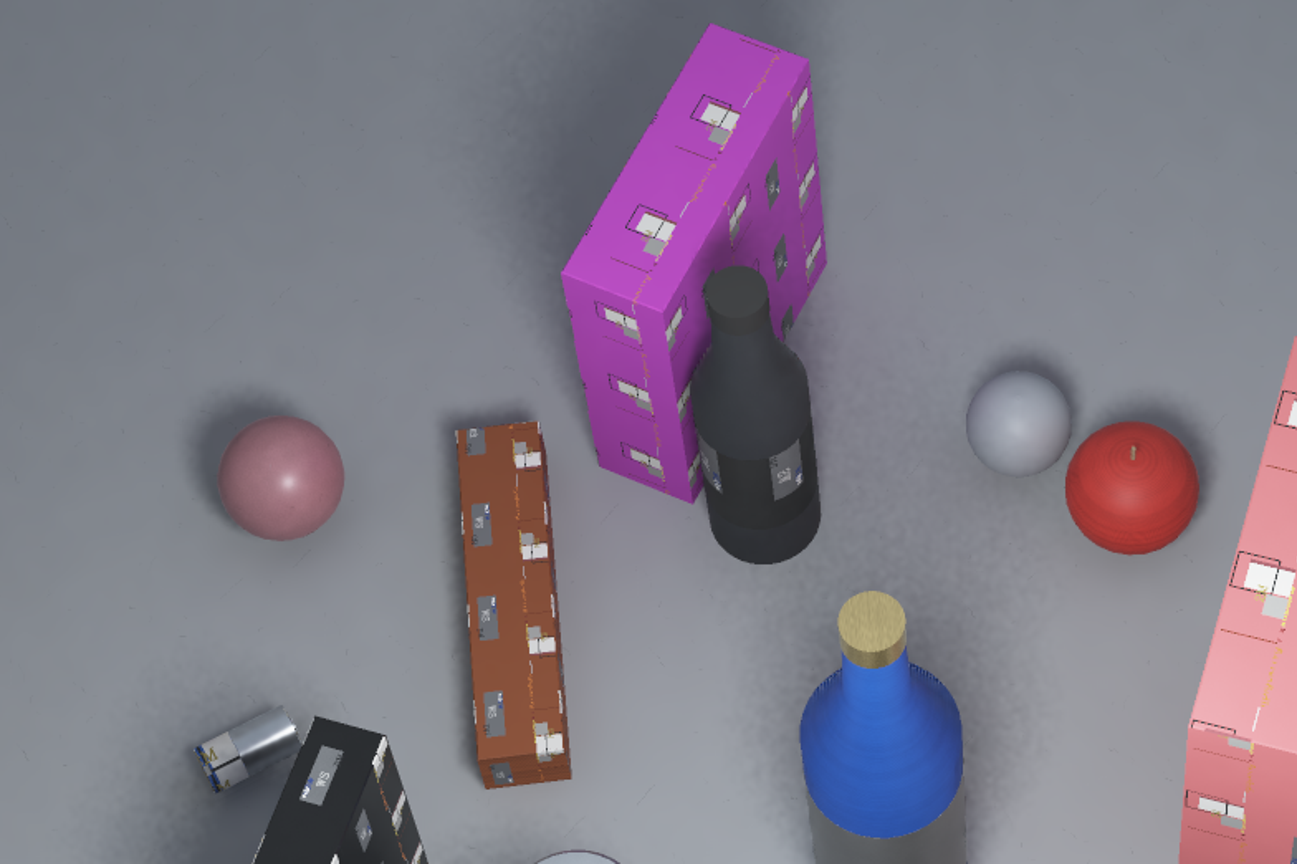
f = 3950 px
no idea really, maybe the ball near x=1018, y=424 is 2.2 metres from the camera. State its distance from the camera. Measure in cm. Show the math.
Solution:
Actual size ~ 5.5 cm
Endpoints: (966, 423), (1071, 423)
Apparent size = 1071 - 966 = 105 px
Distance = focal length * actual size / apparent size = 3950 * 5.5 / 105 = 206.9 cm
